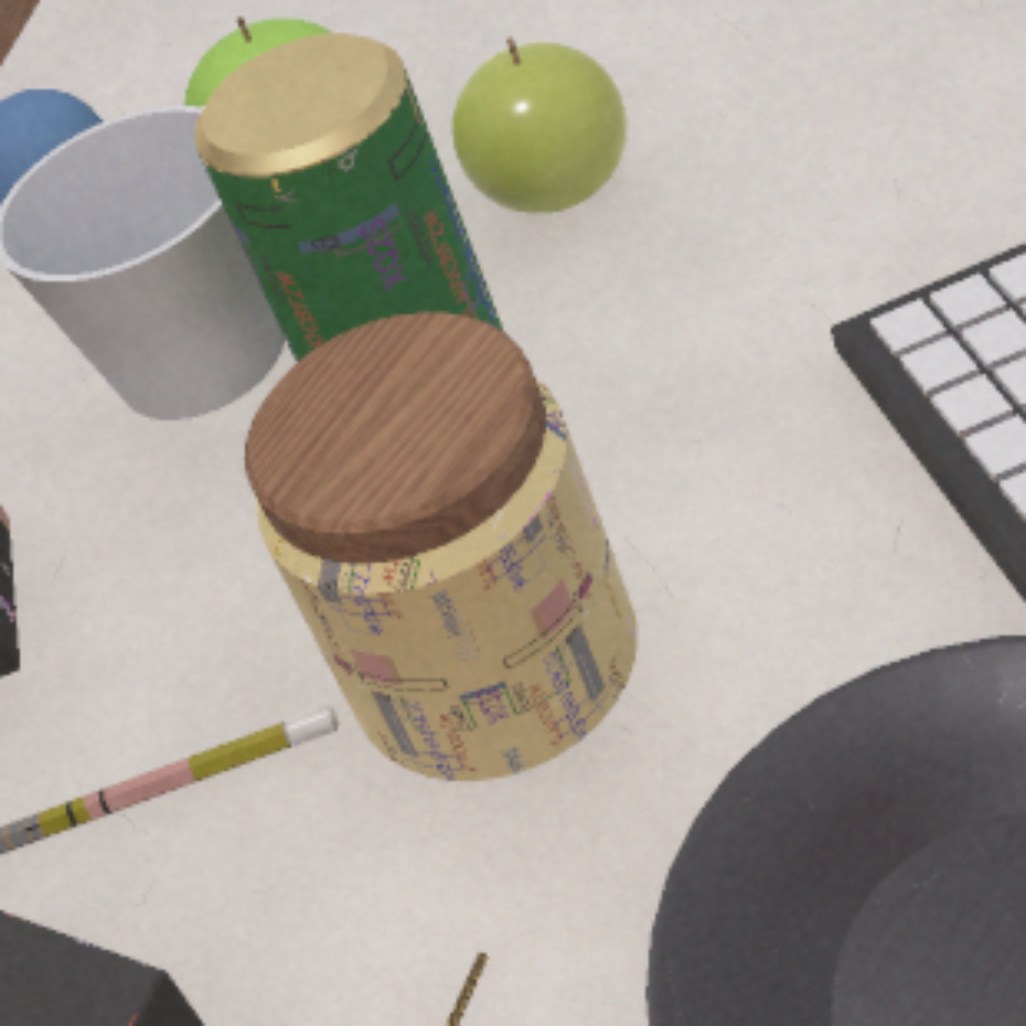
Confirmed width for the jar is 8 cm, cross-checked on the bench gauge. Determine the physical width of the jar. 8 cm
